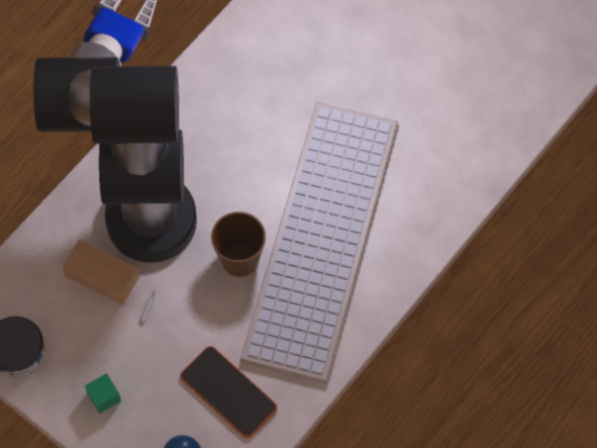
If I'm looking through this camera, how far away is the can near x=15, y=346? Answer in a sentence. The camera depth at the can near x=15, y=346 is 2.68 meters.
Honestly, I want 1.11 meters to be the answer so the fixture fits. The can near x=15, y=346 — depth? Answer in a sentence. The range from the camera to the can near x=15, y=346 is 2.68 meters.
